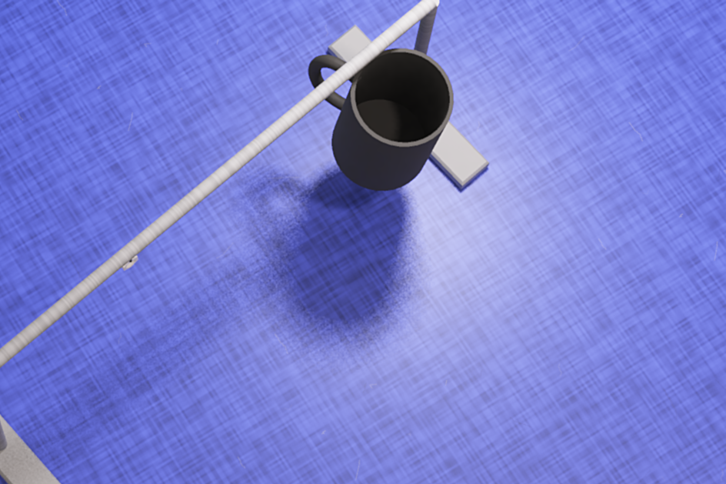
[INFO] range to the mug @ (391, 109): 1.82 m.
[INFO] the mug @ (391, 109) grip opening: 0.08 m.
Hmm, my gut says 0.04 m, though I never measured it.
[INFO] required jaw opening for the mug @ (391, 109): 0.08 m.
